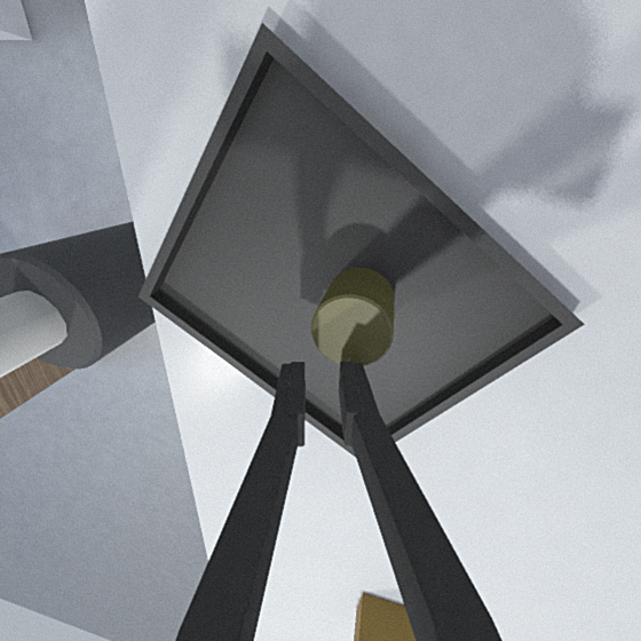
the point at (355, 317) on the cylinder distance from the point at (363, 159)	0.072 m
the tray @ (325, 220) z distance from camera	0.156 m
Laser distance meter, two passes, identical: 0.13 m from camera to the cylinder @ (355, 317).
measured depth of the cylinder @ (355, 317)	0.13 m
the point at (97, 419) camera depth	1.439 m
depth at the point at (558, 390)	0.169 m
